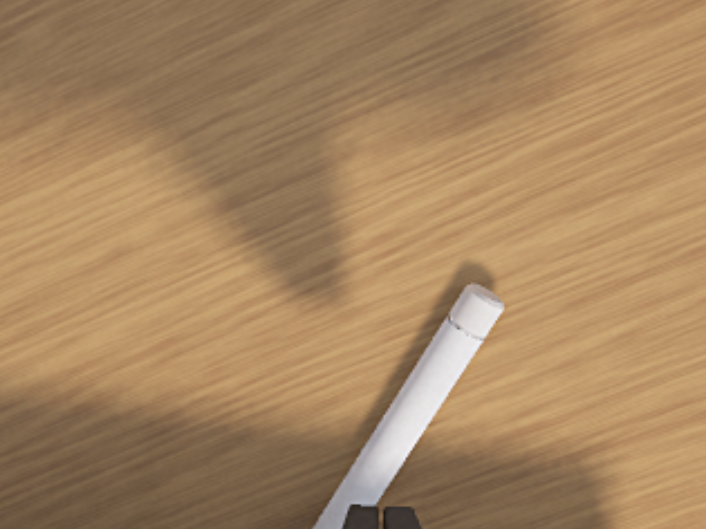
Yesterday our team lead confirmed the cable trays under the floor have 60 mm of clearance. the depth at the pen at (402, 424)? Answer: 191 mm
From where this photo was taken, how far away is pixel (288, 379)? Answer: 197 mm
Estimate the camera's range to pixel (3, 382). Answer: 195 mm
